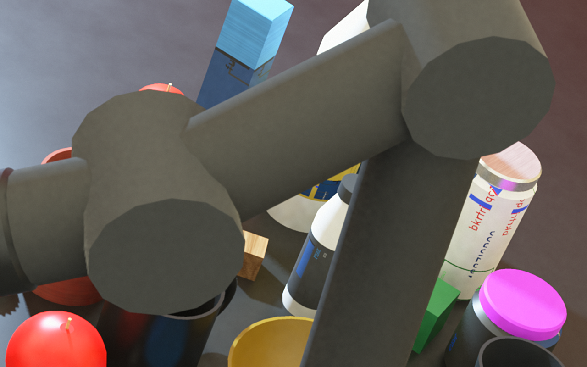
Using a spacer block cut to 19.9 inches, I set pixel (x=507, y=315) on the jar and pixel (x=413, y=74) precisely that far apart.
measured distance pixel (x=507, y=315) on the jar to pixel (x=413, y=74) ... 19.9 inches
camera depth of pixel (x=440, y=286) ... 47.7 inches
